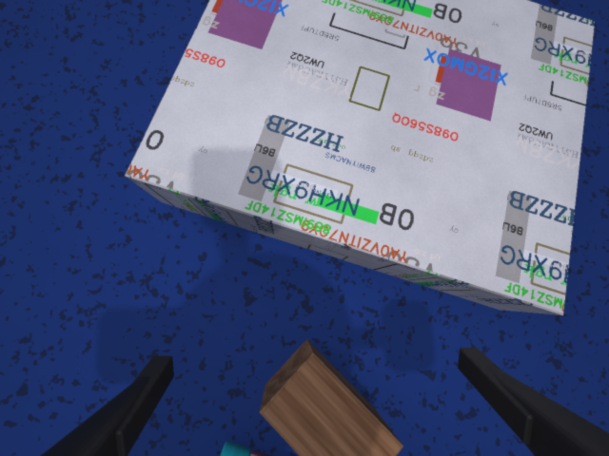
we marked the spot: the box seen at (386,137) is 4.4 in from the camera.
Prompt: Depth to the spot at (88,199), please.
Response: Around 5.2 in

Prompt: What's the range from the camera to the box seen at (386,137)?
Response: 4.4 in

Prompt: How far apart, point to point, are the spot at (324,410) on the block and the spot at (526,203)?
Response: Around 4 in

